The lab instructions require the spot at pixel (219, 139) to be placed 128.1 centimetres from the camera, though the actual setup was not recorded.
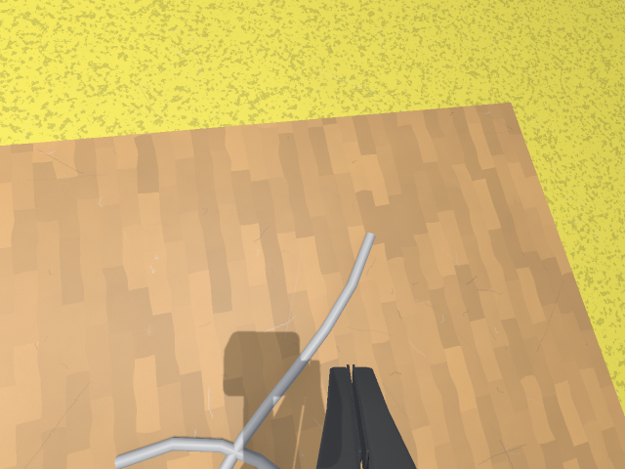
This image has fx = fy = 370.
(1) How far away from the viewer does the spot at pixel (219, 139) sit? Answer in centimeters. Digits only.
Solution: 24.5
